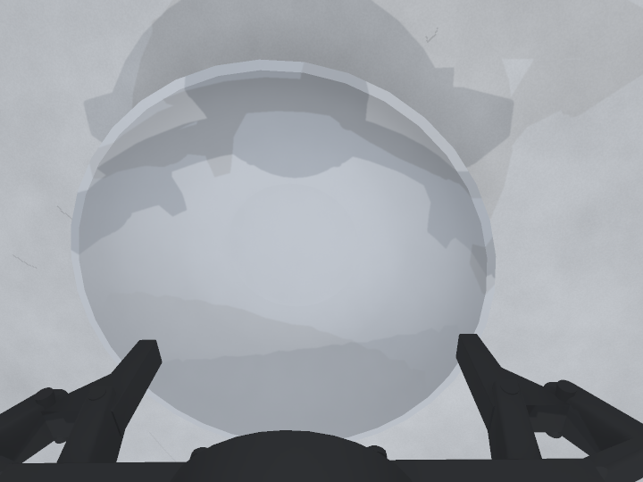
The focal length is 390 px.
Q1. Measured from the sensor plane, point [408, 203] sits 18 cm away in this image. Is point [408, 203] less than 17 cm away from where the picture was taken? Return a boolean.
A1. false

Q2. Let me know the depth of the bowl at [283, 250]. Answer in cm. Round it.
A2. The bowl at [283, 250] sits 21 cm from the camera.

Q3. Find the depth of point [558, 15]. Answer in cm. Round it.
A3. The camera is separated from point [558, 15] by 16 cm.

